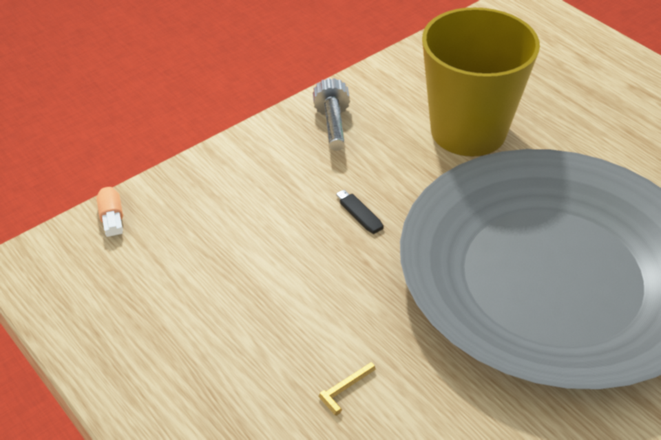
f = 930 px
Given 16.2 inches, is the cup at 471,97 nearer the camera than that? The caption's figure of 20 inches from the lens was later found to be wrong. No
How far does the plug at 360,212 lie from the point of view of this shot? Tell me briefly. The plug at 360,212 sits 25.5 inches from the camera.
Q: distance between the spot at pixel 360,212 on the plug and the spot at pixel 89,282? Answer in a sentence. The distance from the spot at pixel 360,212 on the plug to the spot at pixel 89,282 is 7.5 inches.
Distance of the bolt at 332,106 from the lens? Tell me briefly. The camera depth at the bolt at 332,106 is 27.8 inches.
